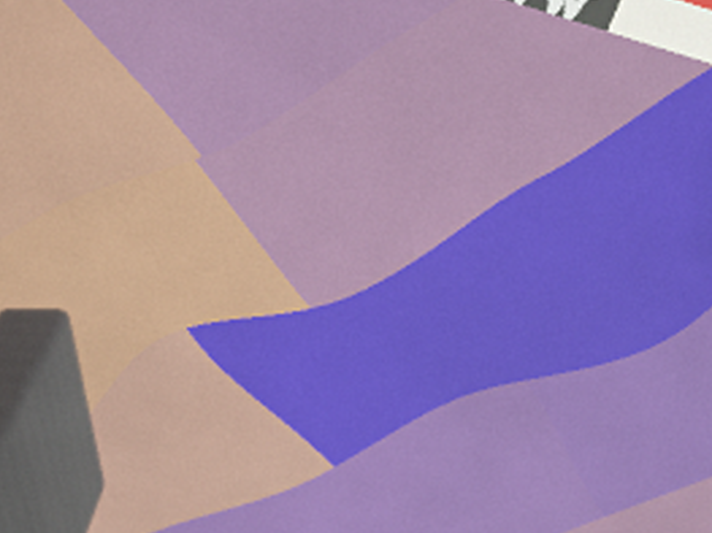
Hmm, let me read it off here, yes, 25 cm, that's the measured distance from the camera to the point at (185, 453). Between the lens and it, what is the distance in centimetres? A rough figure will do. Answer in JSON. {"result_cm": 25}
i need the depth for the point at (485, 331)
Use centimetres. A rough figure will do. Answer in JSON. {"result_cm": 22}
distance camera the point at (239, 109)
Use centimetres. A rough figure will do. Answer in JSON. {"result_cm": 20}
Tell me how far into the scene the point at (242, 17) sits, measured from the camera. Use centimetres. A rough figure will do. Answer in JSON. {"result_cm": 19}
